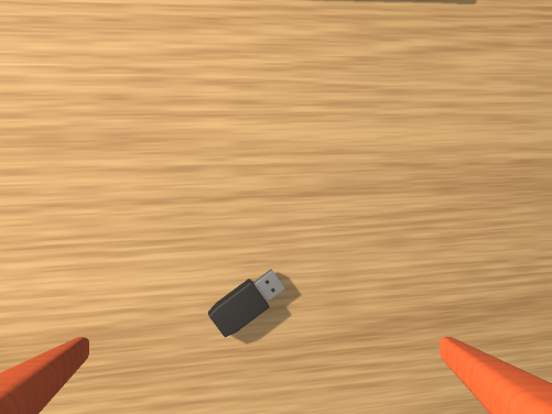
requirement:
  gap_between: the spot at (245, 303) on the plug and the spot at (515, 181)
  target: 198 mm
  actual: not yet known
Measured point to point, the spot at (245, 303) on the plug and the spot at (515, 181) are 169 mm apart.
